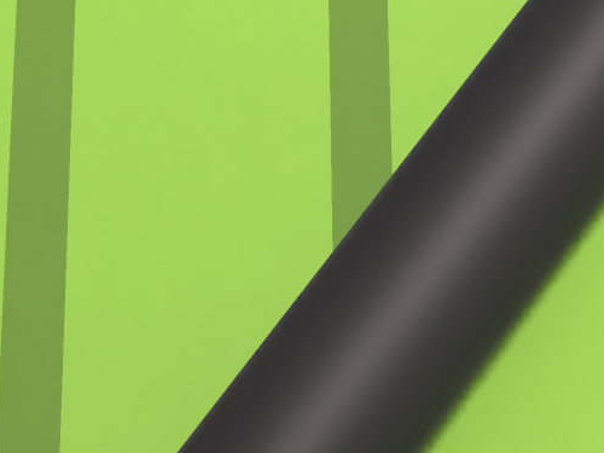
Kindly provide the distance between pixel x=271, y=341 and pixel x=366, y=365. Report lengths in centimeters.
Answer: Approx. 1.4 cm.
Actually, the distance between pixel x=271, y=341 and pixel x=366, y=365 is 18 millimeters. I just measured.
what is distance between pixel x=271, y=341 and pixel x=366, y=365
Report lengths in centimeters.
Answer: 1.8 cm.
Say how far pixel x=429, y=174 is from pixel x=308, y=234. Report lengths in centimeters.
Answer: Approx. 4.3 cm.
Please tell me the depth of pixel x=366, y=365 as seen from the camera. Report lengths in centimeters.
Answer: Approx. 91 cm.
